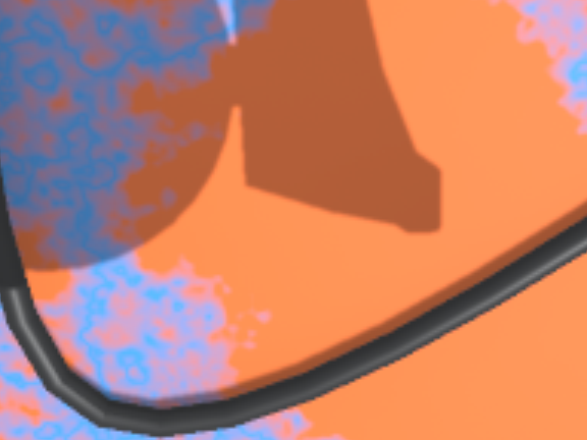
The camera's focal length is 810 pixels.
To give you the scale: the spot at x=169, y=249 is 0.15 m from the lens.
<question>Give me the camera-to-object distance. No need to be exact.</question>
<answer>0.15 m.</answer>
